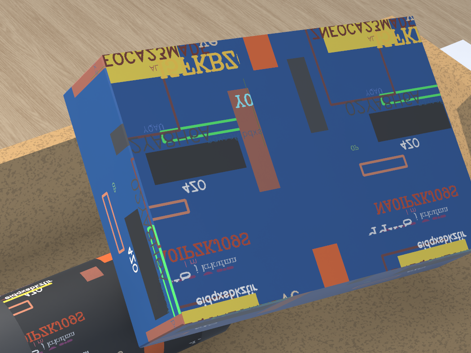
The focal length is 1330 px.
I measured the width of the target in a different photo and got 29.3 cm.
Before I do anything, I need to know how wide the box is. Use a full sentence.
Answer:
The box has a width of 14.9 cm.
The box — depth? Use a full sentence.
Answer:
The z-distance from the camera to the box is 70.3 cm.
